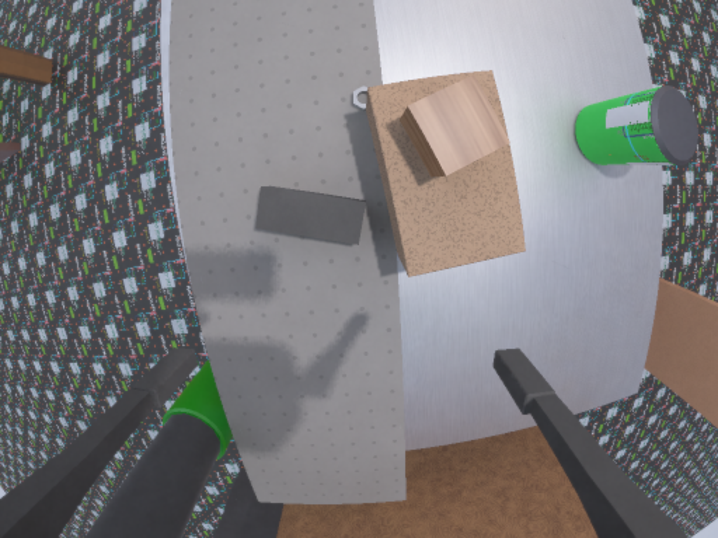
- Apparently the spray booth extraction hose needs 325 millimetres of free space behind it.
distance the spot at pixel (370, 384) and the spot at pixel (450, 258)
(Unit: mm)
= 186
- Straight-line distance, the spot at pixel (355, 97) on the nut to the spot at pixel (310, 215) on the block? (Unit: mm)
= 113
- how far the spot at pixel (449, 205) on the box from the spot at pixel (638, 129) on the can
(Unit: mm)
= 176
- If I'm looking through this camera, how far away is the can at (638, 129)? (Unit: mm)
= 199
